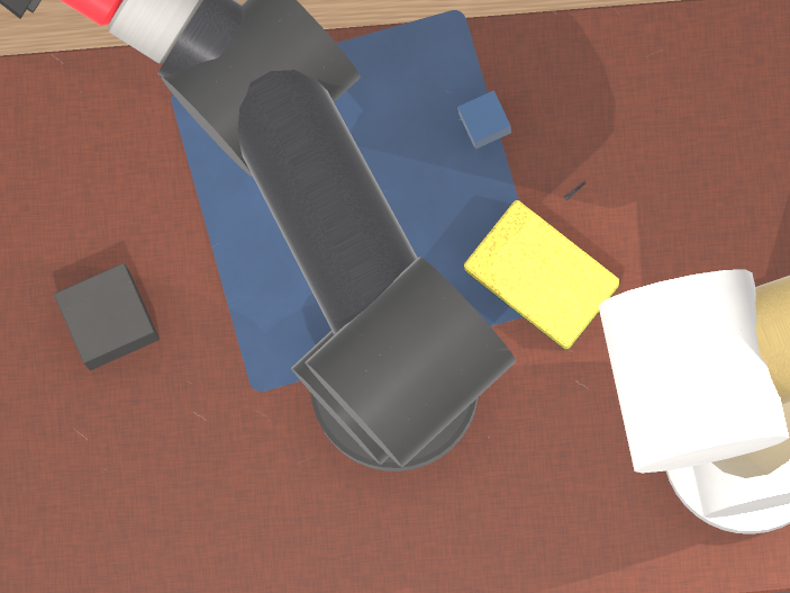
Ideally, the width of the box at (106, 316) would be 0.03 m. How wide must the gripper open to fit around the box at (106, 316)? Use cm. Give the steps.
Distance from the camera ≈ 362.7 cm
Opposite edges: (71, 332), (142, 301)
Span in pixels = √((142 − 71)² + (332 − 301)²) = 77 px
Focal length ≈ 4390 px
Actual span = distance from the camera × span in pixels / focal length = 362.7 × 77 / 4390 = 6.4 cm
